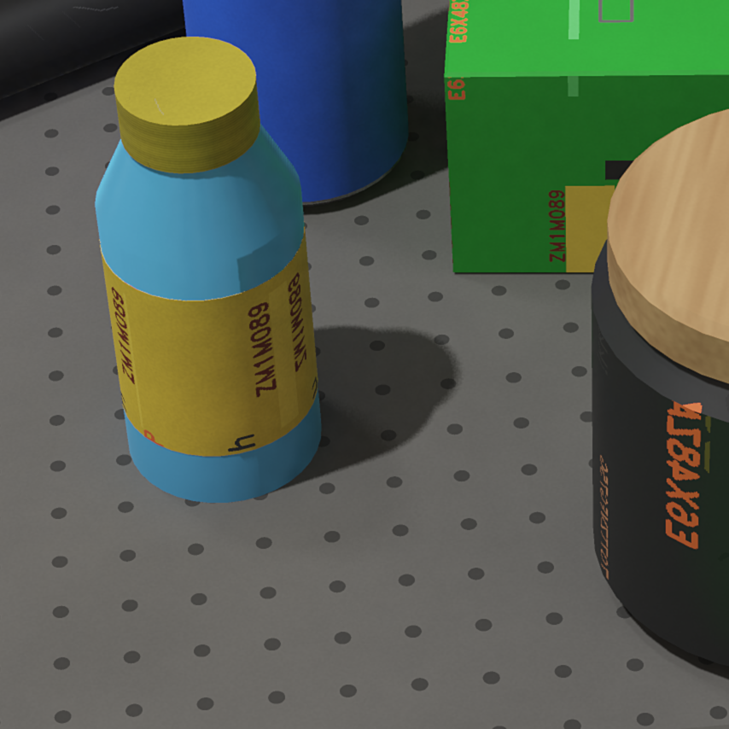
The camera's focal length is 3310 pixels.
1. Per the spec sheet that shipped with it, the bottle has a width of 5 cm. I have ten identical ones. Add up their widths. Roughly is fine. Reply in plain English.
Going by the figure you gave, it's 50 cm.
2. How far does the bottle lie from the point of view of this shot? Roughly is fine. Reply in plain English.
The camera is 80 cm from the bottle.
